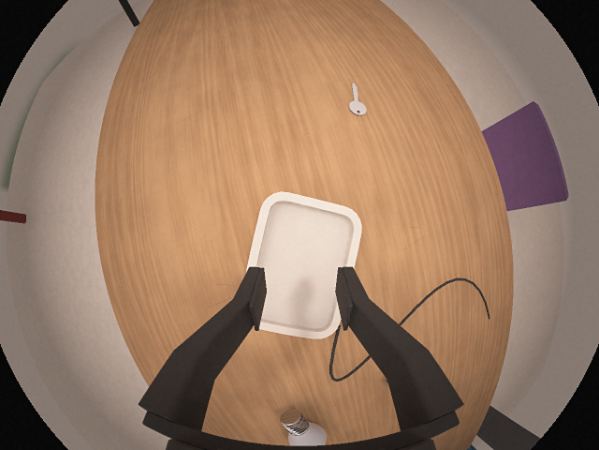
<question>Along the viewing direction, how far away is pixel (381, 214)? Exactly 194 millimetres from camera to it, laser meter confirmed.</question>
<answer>The depth is 194 millimetres.</answer>
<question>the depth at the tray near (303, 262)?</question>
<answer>That's 181 millimetres.</answer>
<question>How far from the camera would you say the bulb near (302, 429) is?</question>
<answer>Depth: 137 millimetres.</answer>
